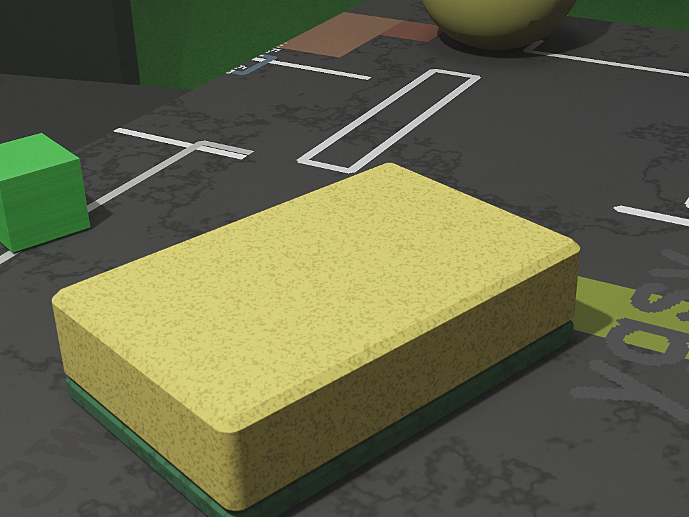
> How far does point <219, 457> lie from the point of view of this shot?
0.224 m
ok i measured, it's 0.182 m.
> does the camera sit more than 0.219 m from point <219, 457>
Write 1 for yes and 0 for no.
0
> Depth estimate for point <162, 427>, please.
0.196 m
